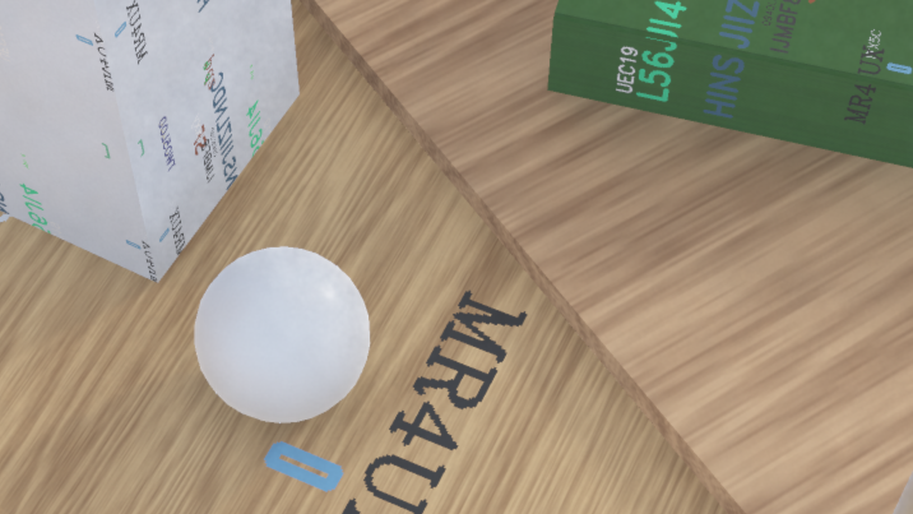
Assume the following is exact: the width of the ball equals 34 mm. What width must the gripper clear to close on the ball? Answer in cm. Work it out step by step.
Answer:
Actual size ≈ 3.4 cm (as stated)
Answer: 3.4 cm
